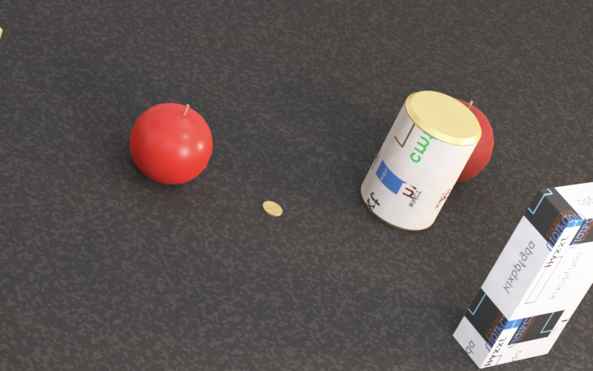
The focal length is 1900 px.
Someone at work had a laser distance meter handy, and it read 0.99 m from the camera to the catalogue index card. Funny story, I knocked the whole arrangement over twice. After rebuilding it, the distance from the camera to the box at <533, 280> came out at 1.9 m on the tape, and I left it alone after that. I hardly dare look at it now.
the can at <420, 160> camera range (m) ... 2.05
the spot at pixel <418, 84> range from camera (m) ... 2.37
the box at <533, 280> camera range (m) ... 1.9
